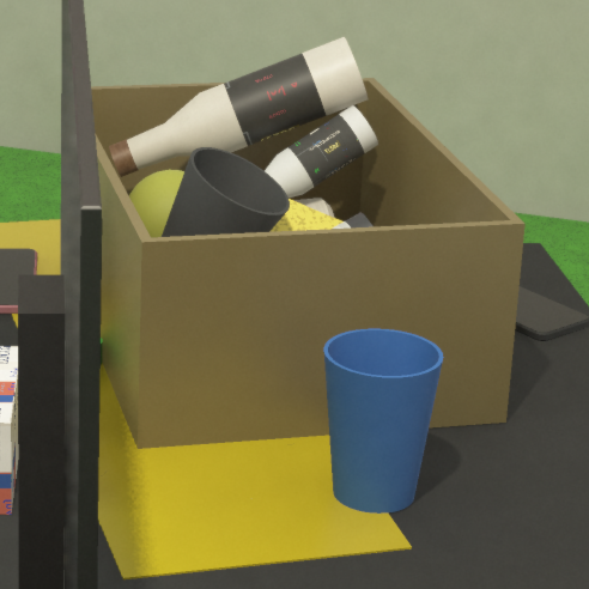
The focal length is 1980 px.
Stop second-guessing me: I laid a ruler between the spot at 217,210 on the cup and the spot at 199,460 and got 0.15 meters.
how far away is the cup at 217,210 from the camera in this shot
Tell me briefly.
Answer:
Depth: 1.16 meters.
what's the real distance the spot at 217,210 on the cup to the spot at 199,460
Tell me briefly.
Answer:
It comes to 0.15 meters.
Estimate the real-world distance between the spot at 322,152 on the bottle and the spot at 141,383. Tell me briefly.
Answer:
It comes to 0.25 meters.
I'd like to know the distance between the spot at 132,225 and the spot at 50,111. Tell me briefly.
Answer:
I get 2.61 meters.
